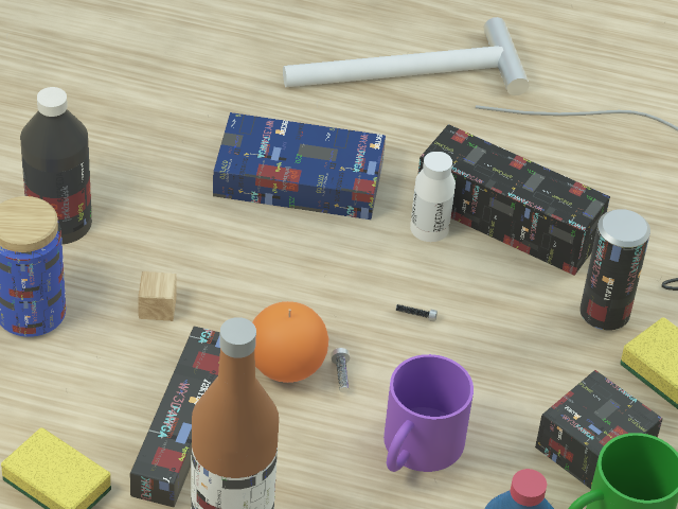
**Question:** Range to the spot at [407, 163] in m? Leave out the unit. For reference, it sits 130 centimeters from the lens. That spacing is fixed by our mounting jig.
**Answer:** 1.3

